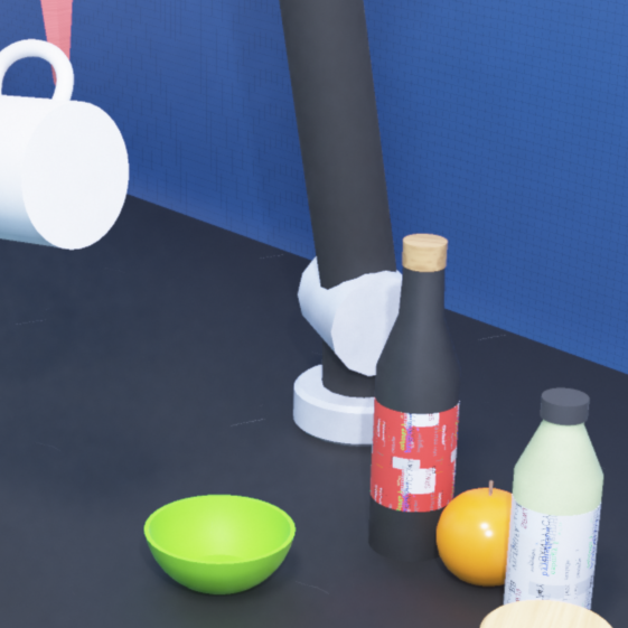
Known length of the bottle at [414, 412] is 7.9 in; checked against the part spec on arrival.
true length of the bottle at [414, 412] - 7.9 in.
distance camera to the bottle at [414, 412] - 41.3 in.
